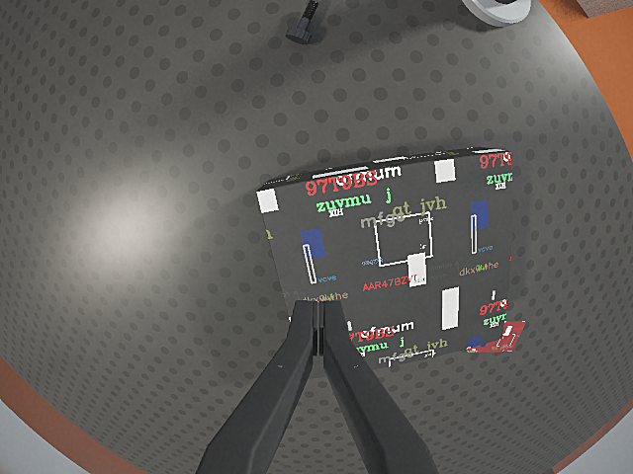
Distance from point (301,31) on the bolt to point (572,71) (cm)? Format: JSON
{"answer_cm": 33.1}
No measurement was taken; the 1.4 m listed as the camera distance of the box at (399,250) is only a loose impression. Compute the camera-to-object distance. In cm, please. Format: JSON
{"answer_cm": 26.4}
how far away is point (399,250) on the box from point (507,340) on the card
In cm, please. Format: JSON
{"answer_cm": 27}
